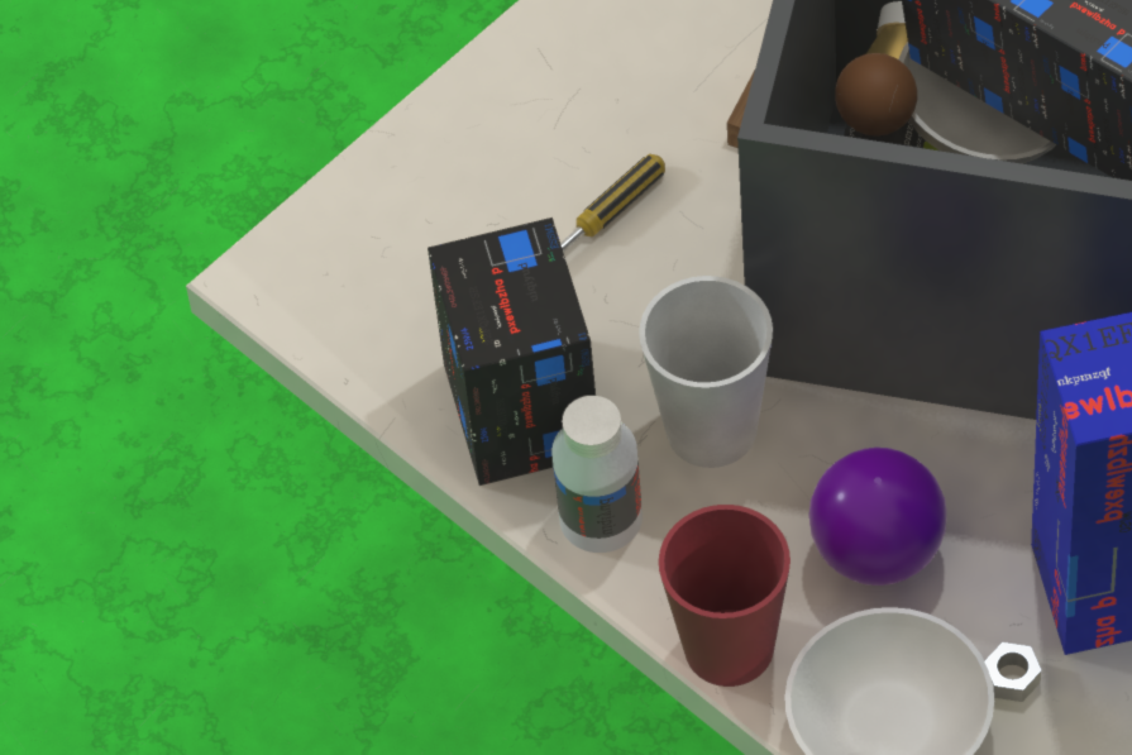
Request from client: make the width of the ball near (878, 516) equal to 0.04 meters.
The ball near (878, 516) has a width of 0.07 meters.
